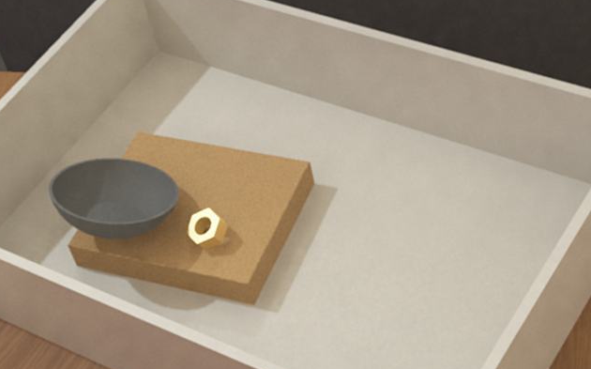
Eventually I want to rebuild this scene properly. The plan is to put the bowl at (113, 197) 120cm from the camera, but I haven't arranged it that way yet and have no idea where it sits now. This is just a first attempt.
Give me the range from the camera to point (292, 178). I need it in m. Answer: 1.35 m
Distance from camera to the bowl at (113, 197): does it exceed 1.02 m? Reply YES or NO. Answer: YES
